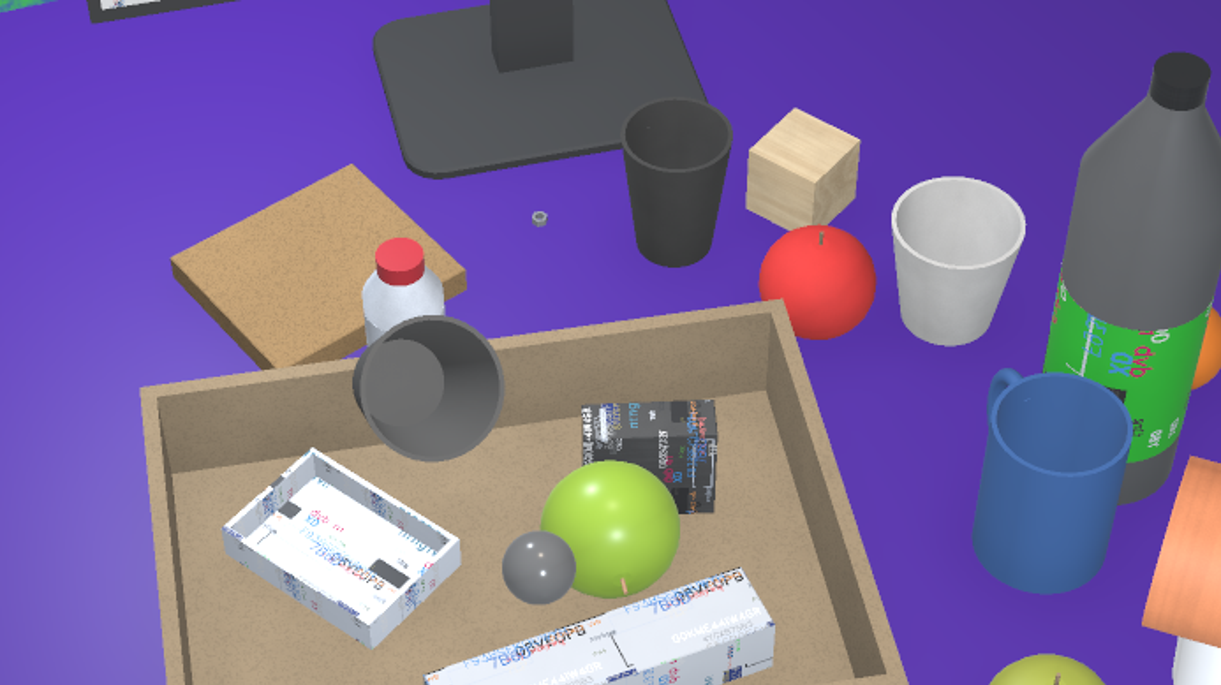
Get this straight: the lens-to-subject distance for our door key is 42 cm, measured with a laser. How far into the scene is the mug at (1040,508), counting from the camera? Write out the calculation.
Real size ≈ 13.0 cm
Endpoints: (1040, 591), (1064, 374)
Size in the image = √((1064 - 1040)² + (591 - 374)²) = 218 px
Focal length ≈ 2600 px
Distance from the camera = focal length · real size / size in the image = 2600 · 13.0 / 218 = 155.0 cm
